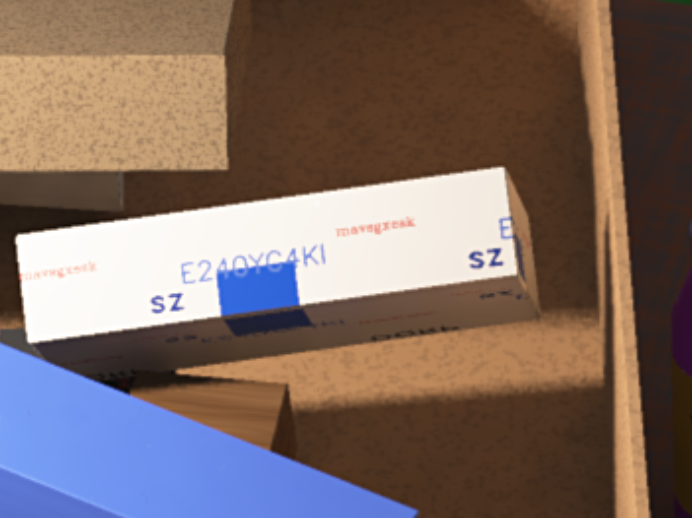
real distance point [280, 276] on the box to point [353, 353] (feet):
0.8
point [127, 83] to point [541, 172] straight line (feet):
0.9
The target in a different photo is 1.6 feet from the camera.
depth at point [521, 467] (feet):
9.7
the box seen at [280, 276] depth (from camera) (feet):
9.1
